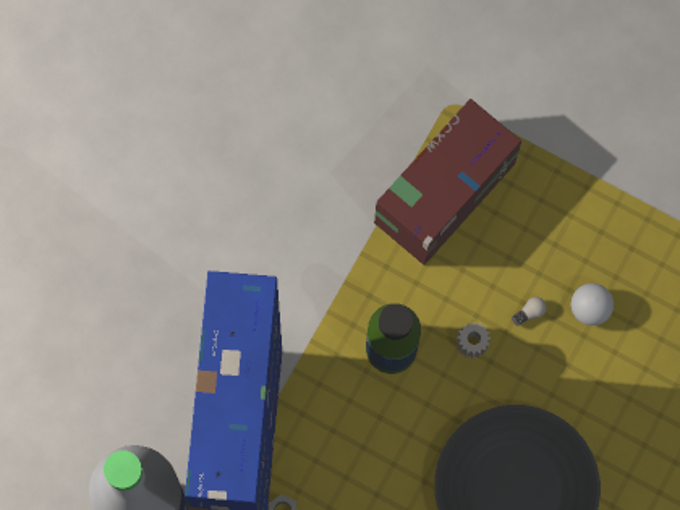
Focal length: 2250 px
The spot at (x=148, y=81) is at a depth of 2.18 m.
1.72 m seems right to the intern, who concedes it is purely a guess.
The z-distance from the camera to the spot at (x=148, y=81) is 2.18 m.
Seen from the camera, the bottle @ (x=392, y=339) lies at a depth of 2 m.
